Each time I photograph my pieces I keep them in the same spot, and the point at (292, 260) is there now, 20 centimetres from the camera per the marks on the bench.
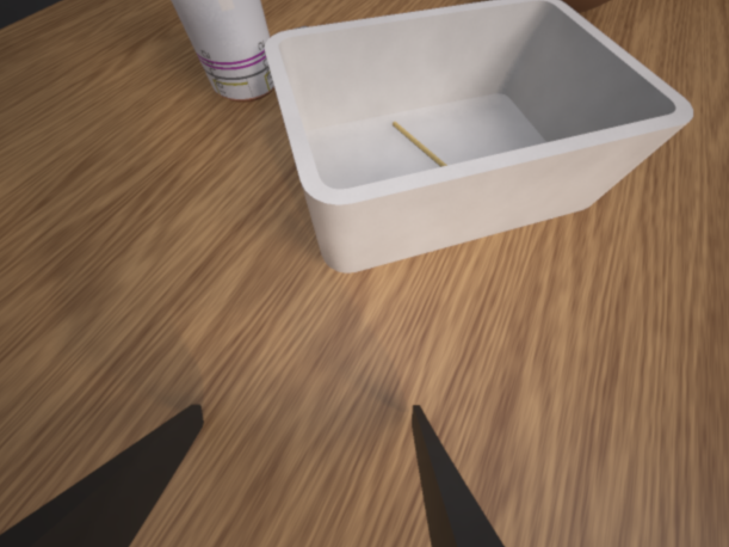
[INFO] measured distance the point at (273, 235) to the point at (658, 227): 30.7 centimetres
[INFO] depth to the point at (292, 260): 20 centimetres
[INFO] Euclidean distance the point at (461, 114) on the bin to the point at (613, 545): 32.5 centimetres
